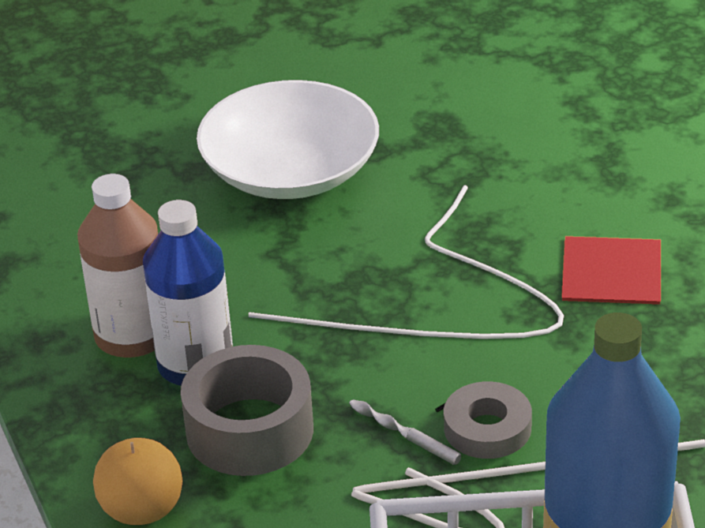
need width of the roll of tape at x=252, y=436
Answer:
0.1 m.
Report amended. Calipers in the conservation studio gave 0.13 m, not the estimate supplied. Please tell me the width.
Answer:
0.13 m.
